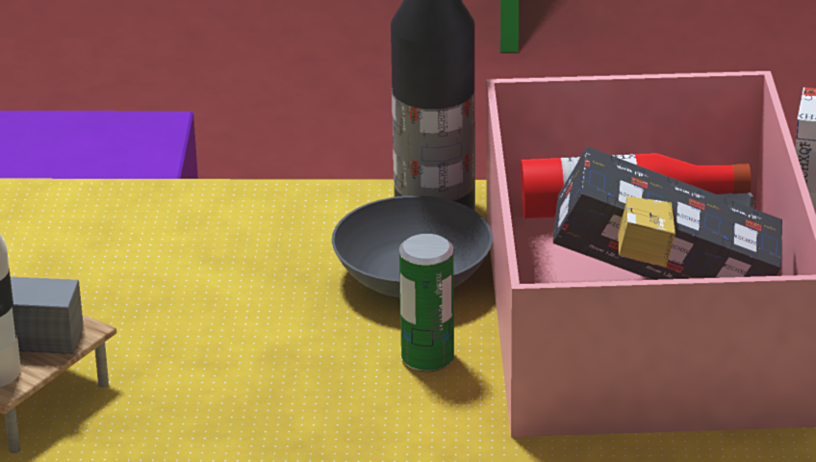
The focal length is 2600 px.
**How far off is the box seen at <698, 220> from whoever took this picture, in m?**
2.52 meters

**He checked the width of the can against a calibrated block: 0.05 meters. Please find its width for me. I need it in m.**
0.05 meters

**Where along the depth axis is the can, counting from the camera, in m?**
2.44 meters

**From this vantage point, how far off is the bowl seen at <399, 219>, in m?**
2.67 meters

